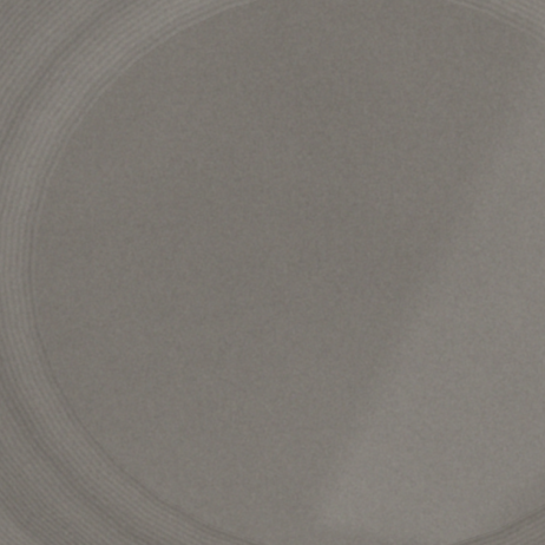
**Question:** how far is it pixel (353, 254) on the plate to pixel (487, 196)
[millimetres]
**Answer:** around 25mm

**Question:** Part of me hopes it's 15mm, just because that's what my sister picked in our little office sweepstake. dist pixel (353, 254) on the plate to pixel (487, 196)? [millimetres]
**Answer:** around 25mm

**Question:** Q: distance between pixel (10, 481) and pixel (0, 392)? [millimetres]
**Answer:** around 17mm

